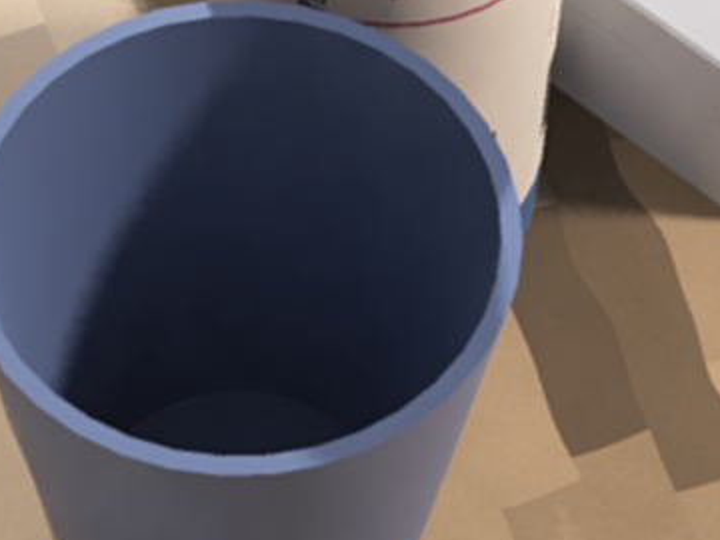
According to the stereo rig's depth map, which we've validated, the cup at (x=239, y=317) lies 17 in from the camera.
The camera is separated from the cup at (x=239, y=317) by 17 in.
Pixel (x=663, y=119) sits 18 in from the camera.
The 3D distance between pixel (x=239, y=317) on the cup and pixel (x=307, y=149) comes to 1.3 in.
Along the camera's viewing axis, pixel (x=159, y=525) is 14.9 in out.
